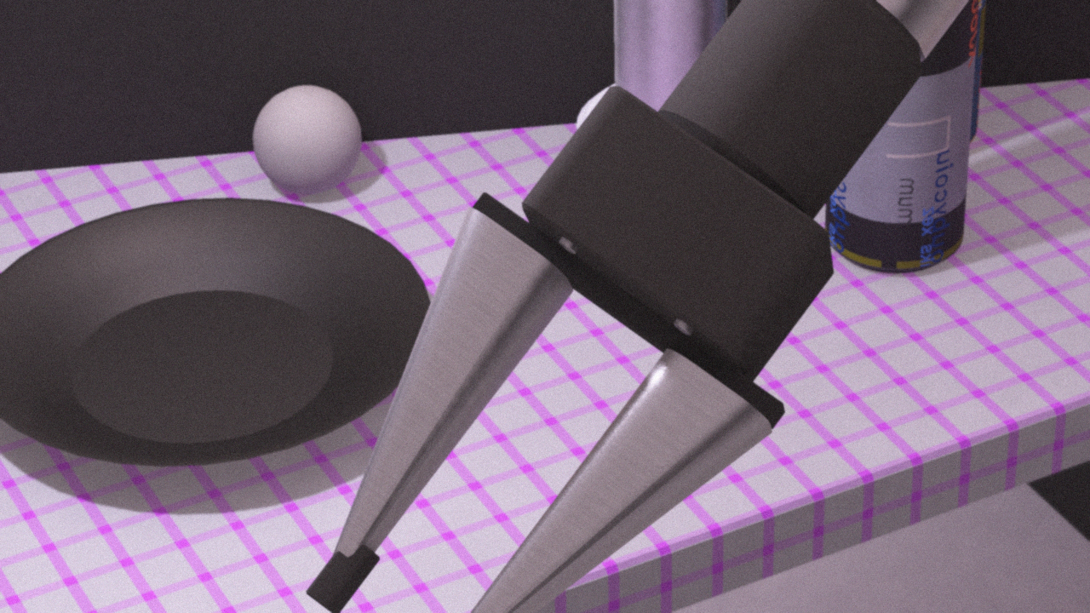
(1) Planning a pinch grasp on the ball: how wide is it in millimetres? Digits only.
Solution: 42
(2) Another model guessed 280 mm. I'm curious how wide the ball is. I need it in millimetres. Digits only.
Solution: 42
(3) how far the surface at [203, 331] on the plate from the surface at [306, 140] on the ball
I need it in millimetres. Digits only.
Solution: 98
